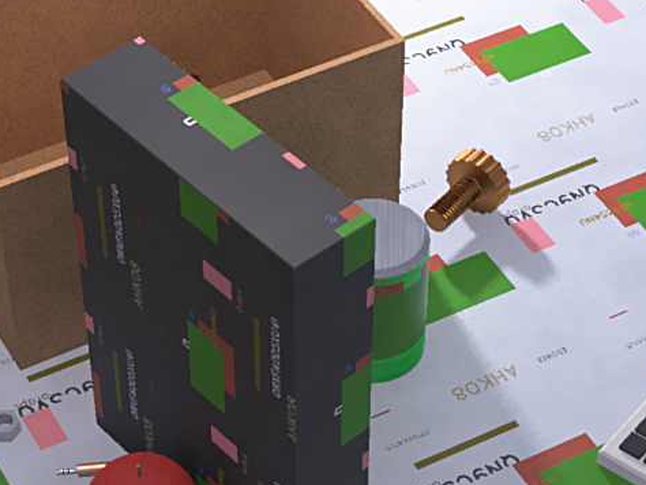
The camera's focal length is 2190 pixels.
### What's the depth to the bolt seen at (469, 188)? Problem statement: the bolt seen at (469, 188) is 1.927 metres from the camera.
1.927 metres.

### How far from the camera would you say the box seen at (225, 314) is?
Around 1.5 metres.

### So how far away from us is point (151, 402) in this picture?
Around 1.673 metres.

